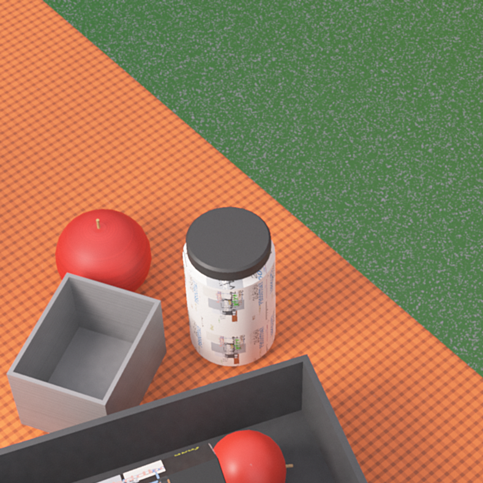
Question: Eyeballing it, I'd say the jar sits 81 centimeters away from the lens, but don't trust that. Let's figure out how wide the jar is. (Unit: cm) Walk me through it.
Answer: Distance ≈ 108.4 cm
Opposite edges: (186, 286), (275, 286)
Size in pixels = 275 - 186 = 89 px
Focal length ≈ 1320 px
Physical size = distance · size in pixels / focal length = 108.4 · 89 / 1320 = 7.3 cm
